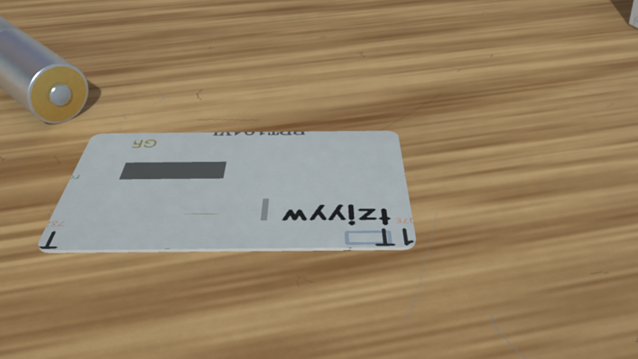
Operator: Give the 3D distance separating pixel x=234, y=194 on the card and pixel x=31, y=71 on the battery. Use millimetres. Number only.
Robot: 73
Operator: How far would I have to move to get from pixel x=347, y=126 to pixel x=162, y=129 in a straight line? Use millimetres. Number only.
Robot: 53
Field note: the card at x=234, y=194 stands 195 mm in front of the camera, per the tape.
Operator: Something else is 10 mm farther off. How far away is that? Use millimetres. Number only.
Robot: 205
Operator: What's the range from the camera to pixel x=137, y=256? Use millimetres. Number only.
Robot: 176
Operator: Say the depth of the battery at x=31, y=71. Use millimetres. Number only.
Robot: 220
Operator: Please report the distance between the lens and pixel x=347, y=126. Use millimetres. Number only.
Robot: 226
